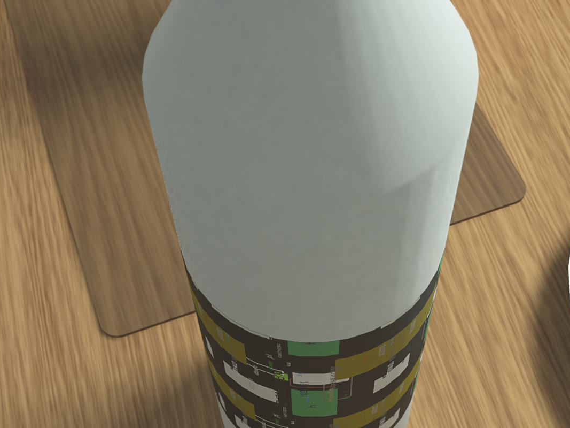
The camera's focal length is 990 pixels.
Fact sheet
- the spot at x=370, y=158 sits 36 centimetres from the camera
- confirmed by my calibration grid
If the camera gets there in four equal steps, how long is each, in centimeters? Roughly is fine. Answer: 9 centimetres
